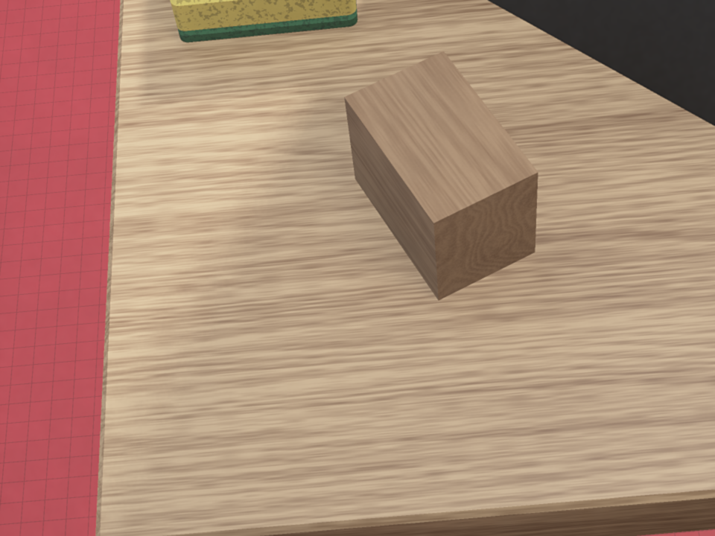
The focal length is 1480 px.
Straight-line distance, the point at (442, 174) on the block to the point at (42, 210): 1014 mm.
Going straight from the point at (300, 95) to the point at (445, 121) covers 93 mm.
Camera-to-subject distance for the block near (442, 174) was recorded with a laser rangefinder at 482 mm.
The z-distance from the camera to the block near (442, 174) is 482 mm.
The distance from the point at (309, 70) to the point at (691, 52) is 146 mm.
